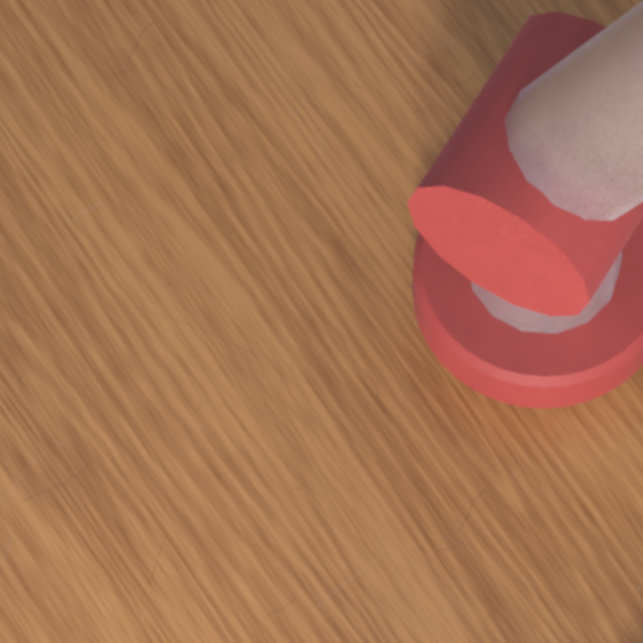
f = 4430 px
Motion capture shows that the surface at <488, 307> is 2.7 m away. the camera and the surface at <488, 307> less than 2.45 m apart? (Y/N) N
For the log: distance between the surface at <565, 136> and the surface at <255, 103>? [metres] 0.4 m
